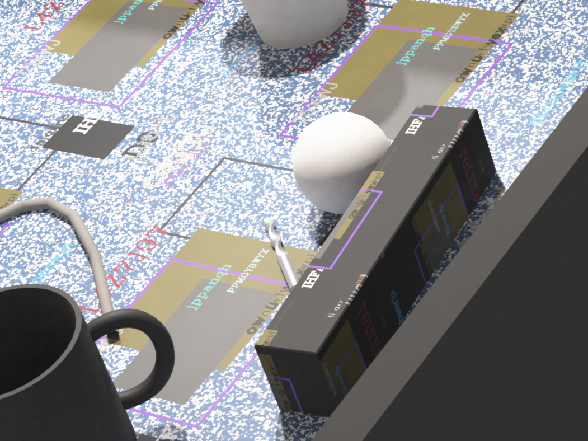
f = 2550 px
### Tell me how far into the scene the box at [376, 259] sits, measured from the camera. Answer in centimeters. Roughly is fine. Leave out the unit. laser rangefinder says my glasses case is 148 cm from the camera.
132

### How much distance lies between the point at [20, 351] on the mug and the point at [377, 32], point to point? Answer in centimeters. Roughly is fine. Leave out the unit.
35

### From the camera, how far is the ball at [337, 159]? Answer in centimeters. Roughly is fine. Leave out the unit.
139

